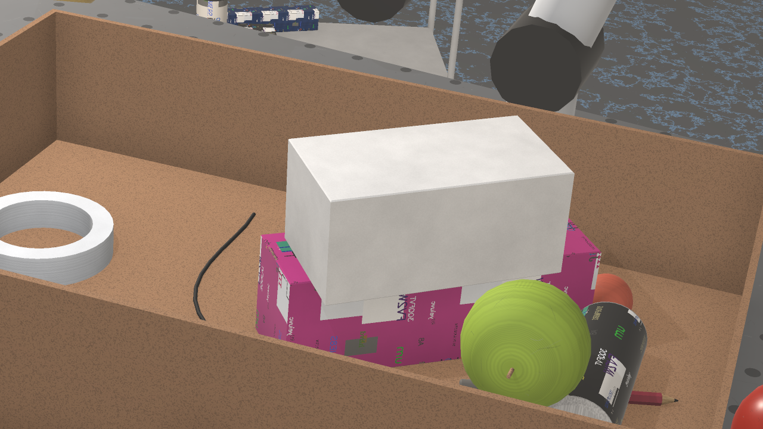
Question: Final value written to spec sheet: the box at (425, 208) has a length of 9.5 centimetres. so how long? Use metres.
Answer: 0.095 meters

